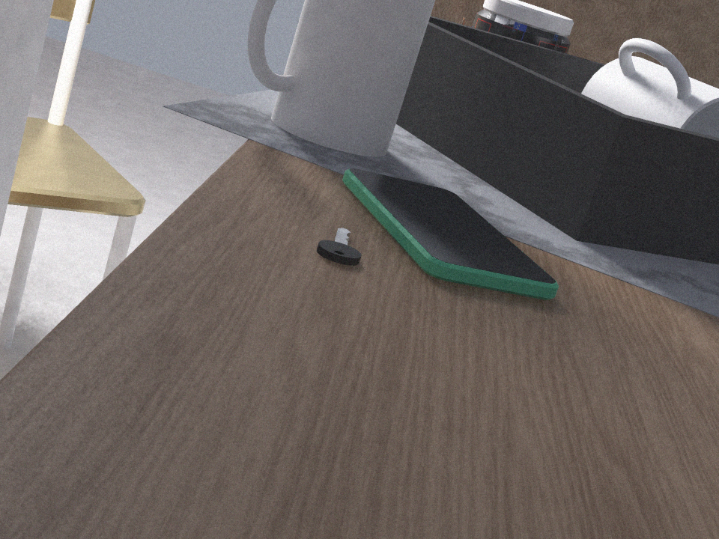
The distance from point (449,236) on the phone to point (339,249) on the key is 0.077 m.
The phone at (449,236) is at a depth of 0.555 m.
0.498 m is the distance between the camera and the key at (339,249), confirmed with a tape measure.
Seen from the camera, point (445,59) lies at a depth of 0.807 m.
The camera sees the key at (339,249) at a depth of 0.498 m.
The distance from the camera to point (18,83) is 1.191 m.
